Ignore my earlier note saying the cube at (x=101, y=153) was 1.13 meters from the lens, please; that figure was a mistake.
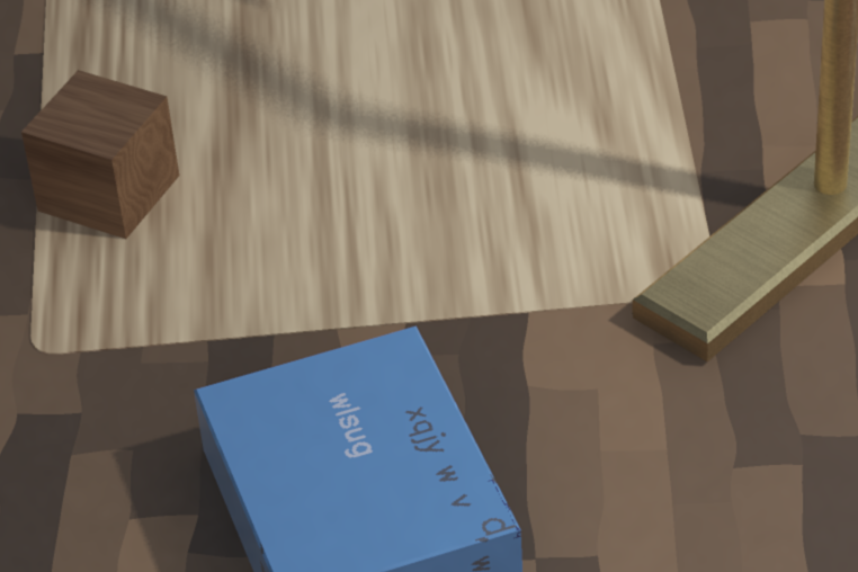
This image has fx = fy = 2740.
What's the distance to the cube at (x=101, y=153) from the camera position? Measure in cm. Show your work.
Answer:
Real span ≈ 5.5 cm
Endpoints: (23, 128), (177, 177)
Apparent span = √((177 − 23)² + (177 − 128)²) = 162 px
Depth = focal length × real span / apparent span = 2740 × 5.5 / 162 = 93.0 cm
